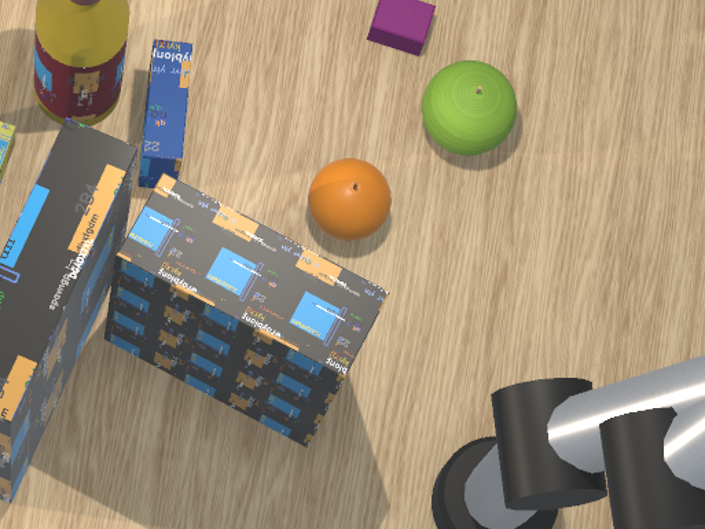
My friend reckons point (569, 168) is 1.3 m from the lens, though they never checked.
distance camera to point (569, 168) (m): 1.8
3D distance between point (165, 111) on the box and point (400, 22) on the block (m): 0.2
